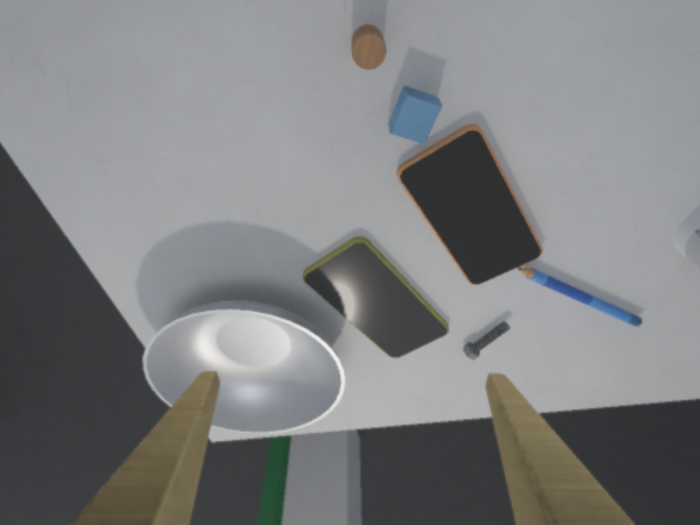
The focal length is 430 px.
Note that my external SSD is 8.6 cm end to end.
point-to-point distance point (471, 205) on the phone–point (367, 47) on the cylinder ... 14.7 cm
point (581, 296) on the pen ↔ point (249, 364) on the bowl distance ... 33.7 cm
